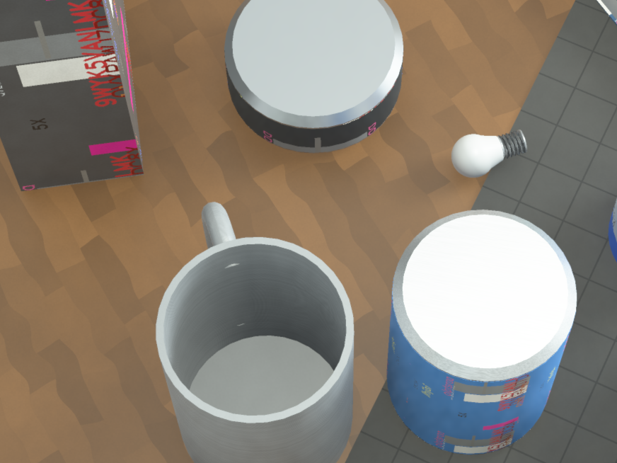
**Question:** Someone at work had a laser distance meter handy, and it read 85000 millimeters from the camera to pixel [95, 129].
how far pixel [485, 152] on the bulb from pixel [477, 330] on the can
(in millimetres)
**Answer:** Close to 153 millimeters.

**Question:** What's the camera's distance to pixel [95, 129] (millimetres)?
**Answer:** Roughly 818 millimeters. The 85000 millimeters figure must have the wrong number or unit.

